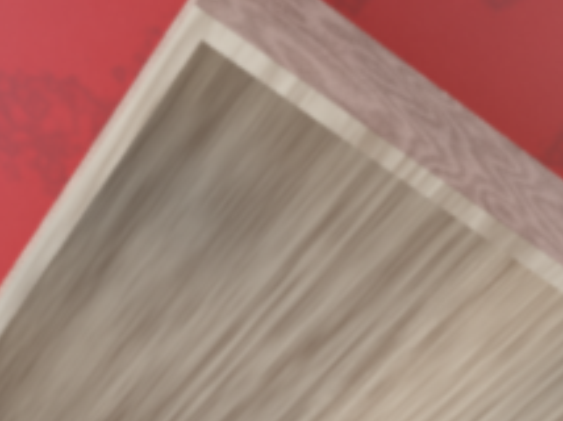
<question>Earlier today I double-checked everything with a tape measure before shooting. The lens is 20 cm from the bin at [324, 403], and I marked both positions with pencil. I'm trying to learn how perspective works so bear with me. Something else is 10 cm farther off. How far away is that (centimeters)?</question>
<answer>30 cm</answer>
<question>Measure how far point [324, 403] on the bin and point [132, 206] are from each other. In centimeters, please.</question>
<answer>6.6 cm</answer>
